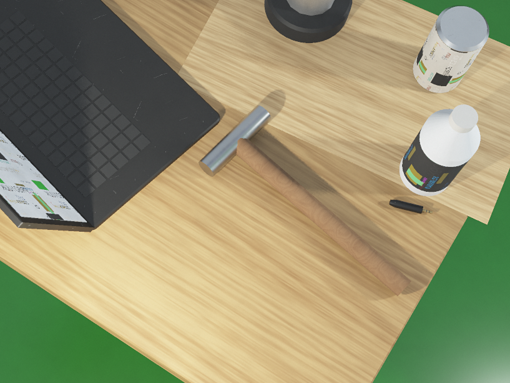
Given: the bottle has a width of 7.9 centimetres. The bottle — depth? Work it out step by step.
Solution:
True span = 7.9 cm (from the question)
Opposite edges: (419, 131), (463, 166)
Apparent span = √((463 − 419)² + (166 − 131)²) = 56 px
Focal length ≈ 950 px
Depth = focal length × true span ÷ apparent span = 950 × 7.9 ÷ 56 = 134.0 cm
